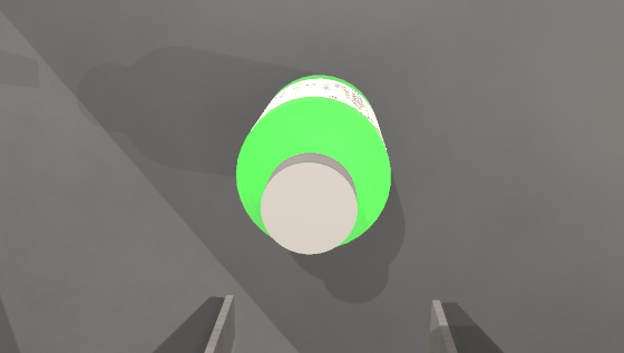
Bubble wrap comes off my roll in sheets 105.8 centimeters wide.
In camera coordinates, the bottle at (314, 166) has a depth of 18.7 centimeters.
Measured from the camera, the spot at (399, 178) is 30.5 centimeters away.
